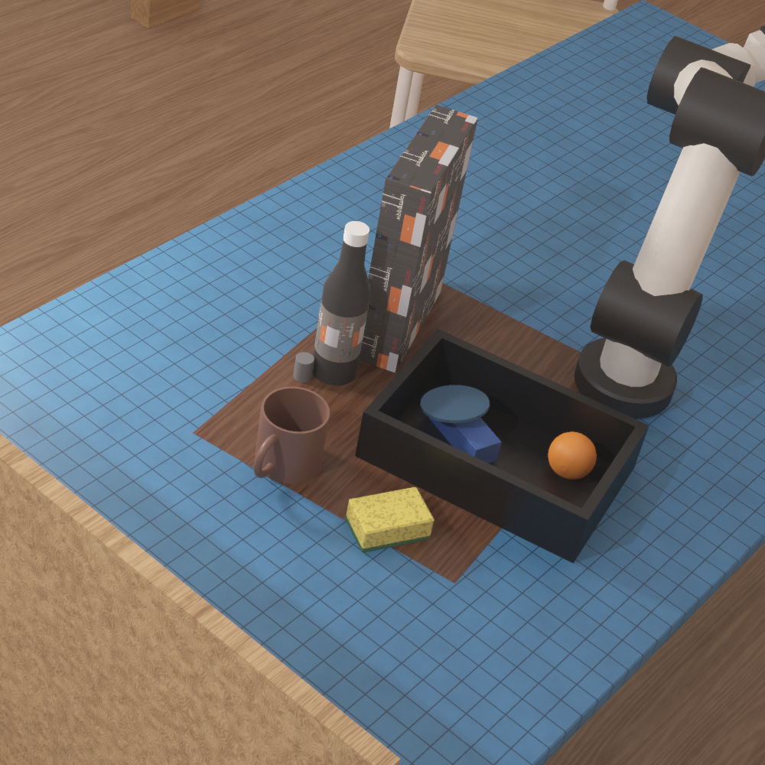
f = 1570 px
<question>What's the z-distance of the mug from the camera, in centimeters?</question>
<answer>185 cm</answer>
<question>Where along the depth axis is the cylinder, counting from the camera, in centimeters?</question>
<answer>201 cm</answer>
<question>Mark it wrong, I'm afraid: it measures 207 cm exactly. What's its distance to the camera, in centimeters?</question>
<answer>207 cm</answer>
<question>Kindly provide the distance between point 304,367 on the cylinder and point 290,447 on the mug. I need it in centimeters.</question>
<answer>20 cm</answer>
